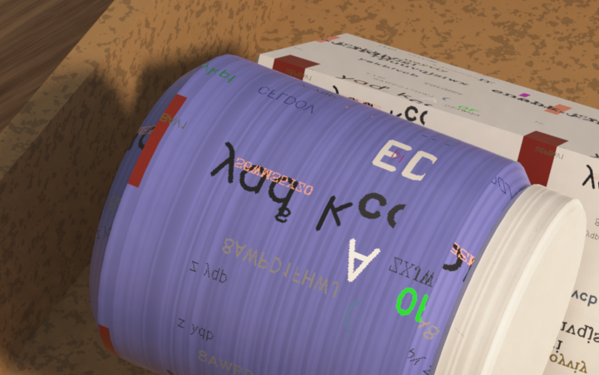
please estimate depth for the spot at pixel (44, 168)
0.682 m.
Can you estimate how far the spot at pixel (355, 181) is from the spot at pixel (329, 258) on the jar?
0.022 m.
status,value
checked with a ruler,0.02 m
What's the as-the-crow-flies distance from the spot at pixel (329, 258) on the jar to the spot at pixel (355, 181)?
0.02 m.
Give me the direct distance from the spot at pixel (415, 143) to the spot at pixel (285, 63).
0.076 m.
